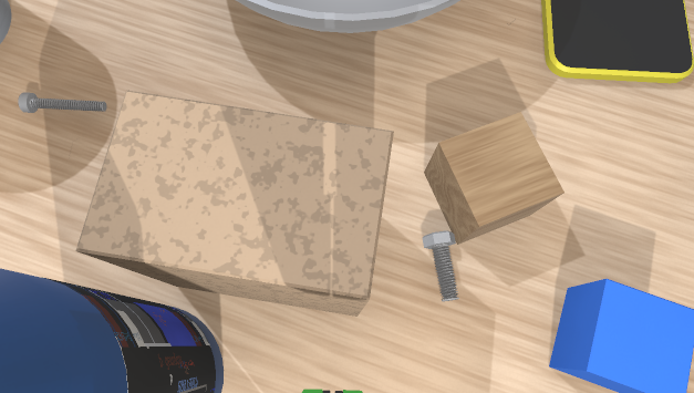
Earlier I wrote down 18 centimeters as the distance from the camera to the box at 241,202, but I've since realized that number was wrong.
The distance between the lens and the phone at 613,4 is 26 centimeters.
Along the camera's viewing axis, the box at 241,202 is 14 centimeters out.
